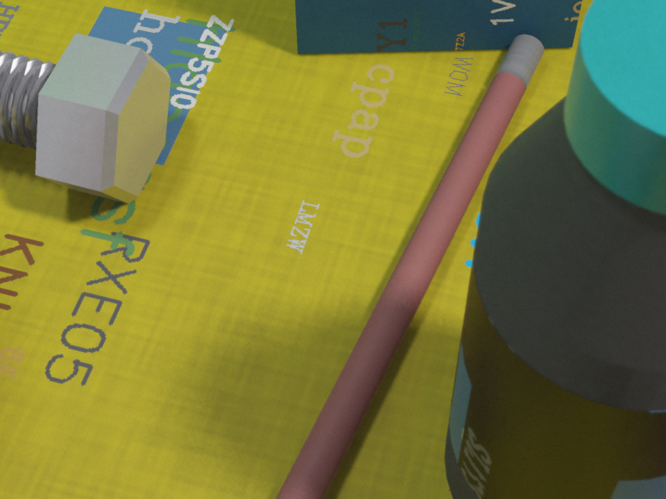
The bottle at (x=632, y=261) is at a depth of 14.8 centimetres.
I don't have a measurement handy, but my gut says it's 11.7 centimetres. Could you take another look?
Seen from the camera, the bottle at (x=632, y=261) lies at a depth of 14.8 centimetres.
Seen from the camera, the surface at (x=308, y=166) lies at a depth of 27.4 centimetres.
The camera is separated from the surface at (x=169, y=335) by 24.9 centimetres.
